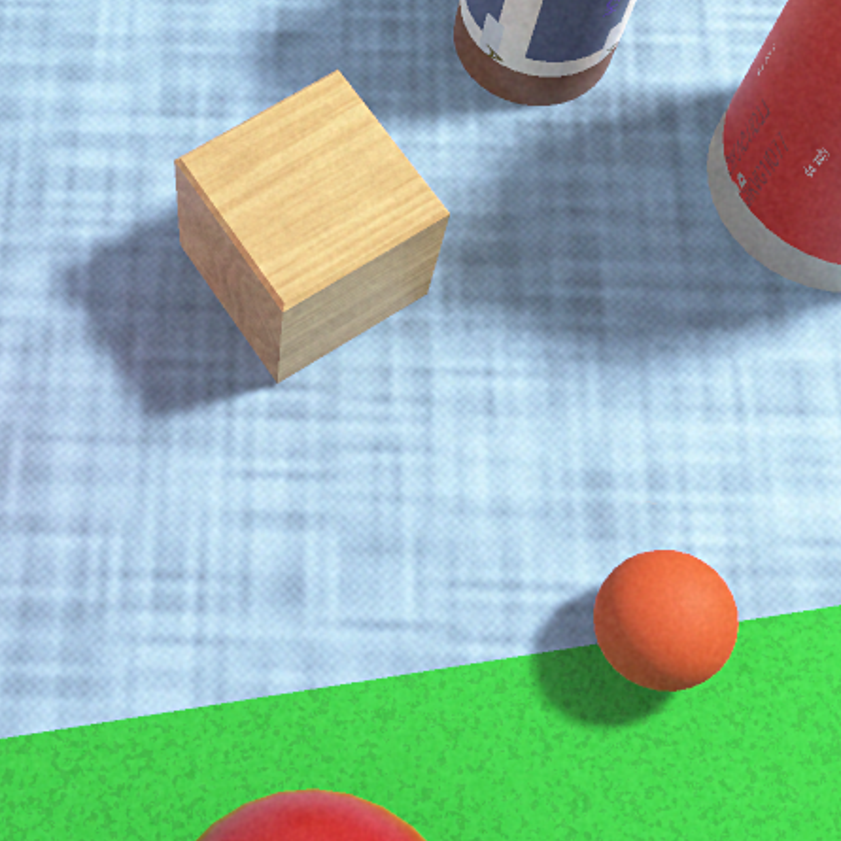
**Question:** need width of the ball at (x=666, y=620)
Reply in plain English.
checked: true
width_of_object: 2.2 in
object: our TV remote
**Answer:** Edge to edge, the ball at (x=666, y=620) spans 1.2 in.

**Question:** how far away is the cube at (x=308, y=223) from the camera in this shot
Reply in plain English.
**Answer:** Seen from the camera, the cube at (x=308, y=223) lies at a depth of 14 in.

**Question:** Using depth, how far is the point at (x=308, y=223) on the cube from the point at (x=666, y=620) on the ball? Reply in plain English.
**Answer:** Measured point to point, the point at (x=308, y=223) on the cube and the point at (x=666, y=620) on the ball are 4.8 in apart.

